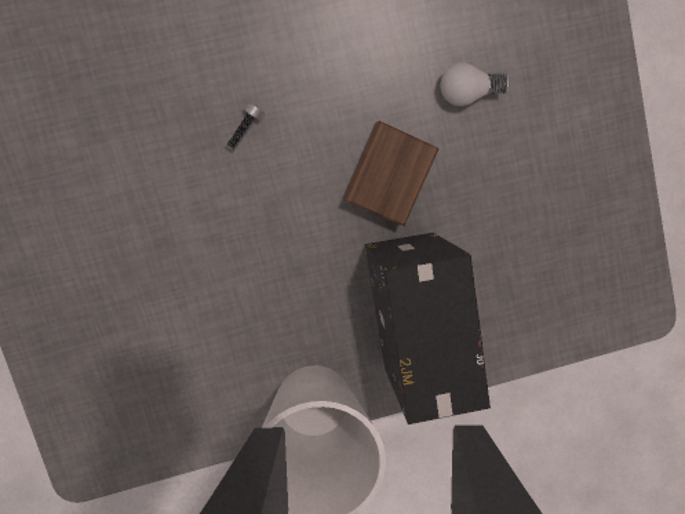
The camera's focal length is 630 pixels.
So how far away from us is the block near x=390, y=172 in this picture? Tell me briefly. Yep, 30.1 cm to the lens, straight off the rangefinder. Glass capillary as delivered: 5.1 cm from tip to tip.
You said it's 30.1 cm.
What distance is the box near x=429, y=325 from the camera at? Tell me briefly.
The camera is 25.7 cm from the box near x=429, y=325.
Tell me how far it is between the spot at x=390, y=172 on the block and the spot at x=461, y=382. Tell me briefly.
I get 10.5 cm.
